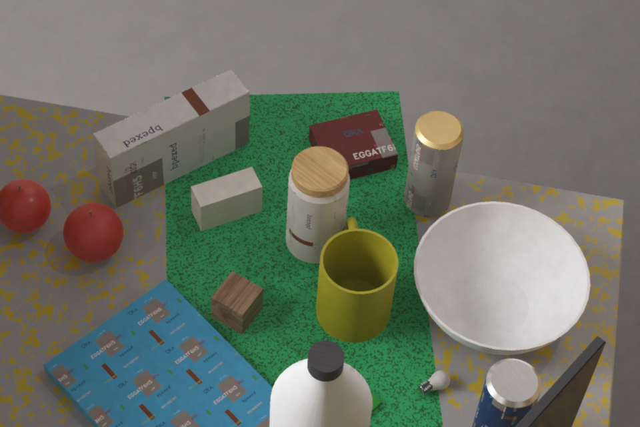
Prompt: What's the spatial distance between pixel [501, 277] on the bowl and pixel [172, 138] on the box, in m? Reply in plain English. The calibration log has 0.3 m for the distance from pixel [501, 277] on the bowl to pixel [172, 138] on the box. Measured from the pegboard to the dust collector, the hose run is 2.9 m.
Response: The Euclidean distance from pixel [501, 277] on the bowl to pixel [172, 138] on the box measures 0.3 m.

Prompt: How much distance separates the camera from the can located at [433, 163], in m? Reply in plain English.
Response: The camera depth at the can located at [433, 163] is 1.2 m.

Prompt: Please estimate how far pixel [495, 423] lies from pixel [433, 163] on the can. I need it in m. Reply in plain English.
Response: Going straight from pixel [433, 163] on the can to pixel [495, 423] covers 0.2 m.

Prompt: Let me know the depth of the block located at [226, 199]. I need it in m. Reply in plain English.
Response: The distance from the camera to the block located at [226, 199] is 1.2 m.

